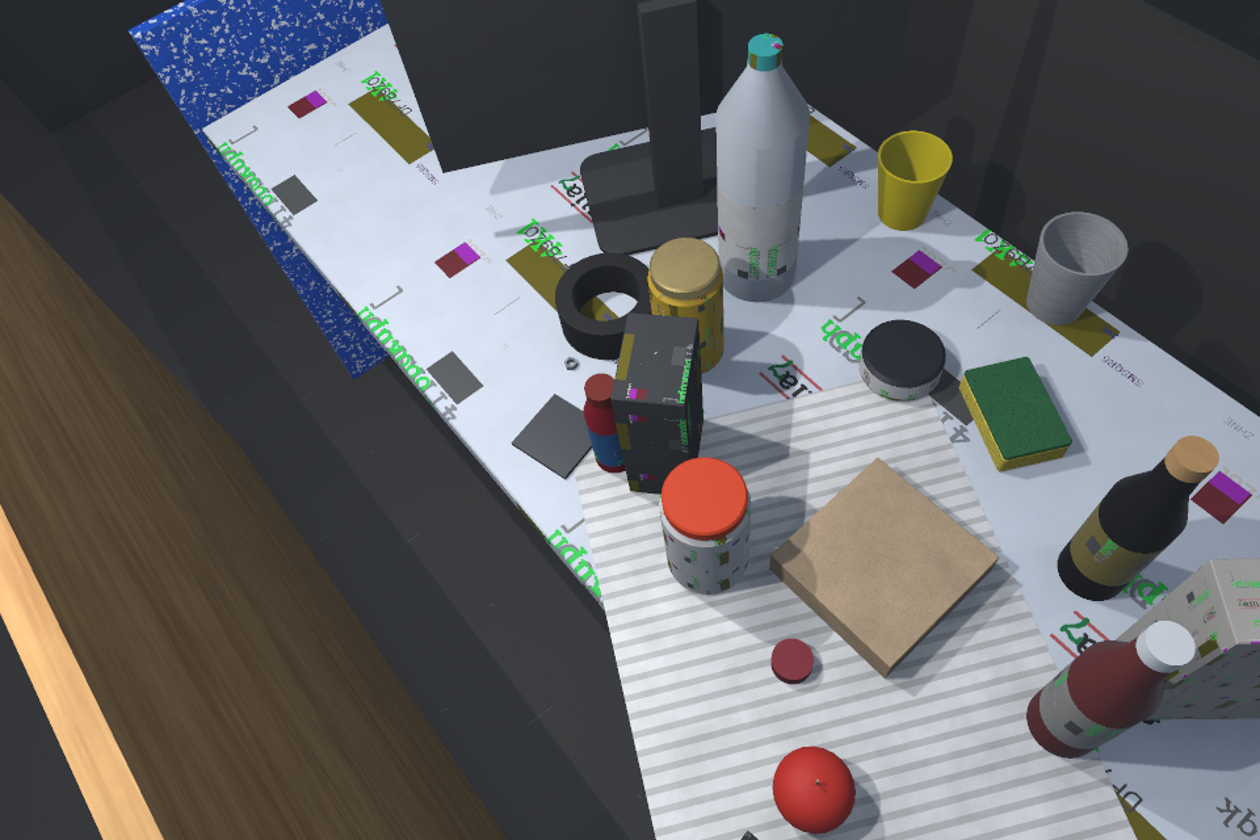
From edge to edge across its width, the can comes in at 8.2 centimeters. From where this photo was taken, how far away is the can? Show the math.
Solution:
Real size = 8.2 cm (given)
Opposite edges: (861, 350), (941, 370)
Size in pixels = √((941 − 861)² + (370 − 350)²) = 82 px
Focal length ≈ 940 px
Depth = focal length × real size ÷ size in pixels = 940 × 8.2 ÷ 82 = 94.0 cm
